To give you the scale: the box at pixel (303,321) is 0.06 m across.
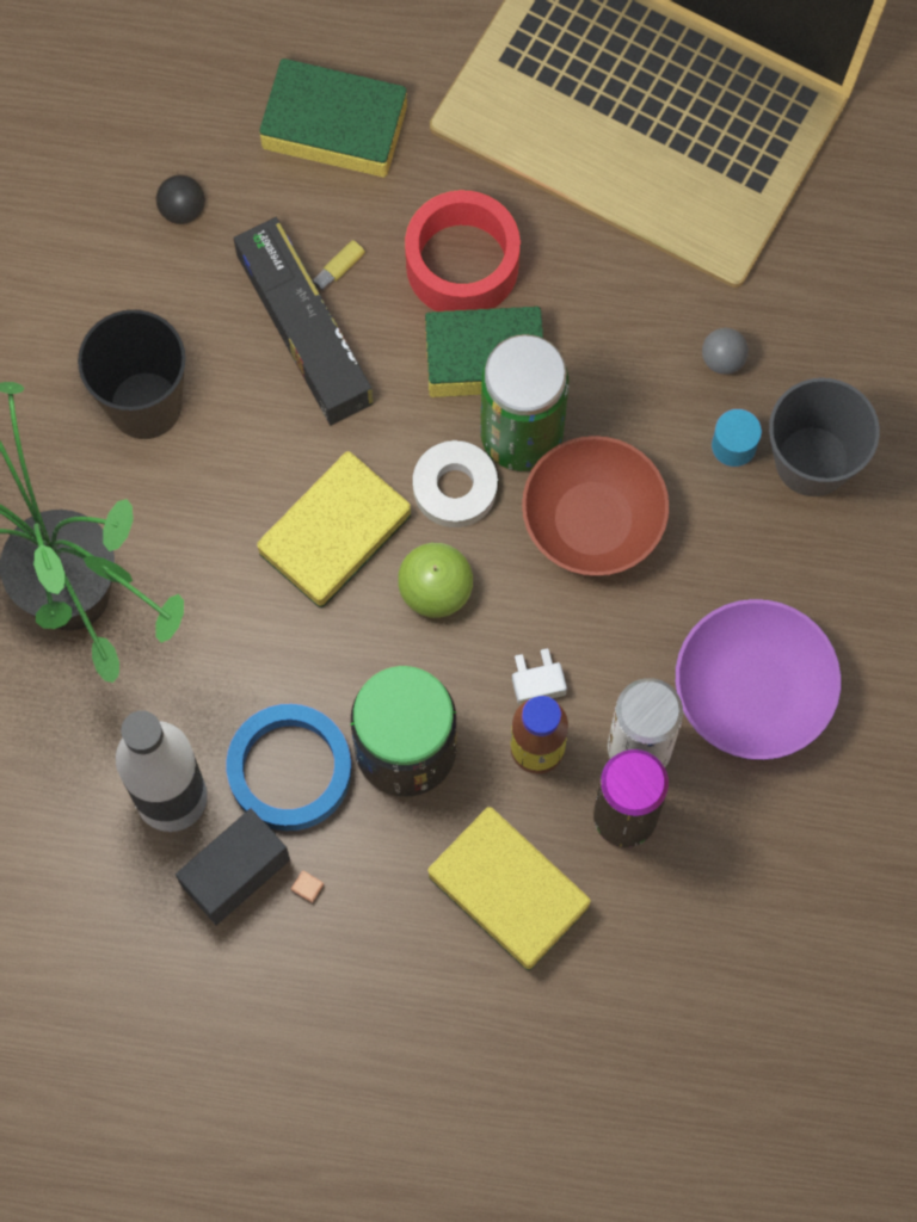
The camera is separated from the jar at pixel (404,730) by 2.9 m.
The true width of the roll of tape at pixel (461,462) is 0.09 m.
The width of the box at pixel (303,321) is 0.06 m.
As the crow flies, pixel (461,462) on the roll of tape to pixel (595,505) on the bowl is 0.16 m.
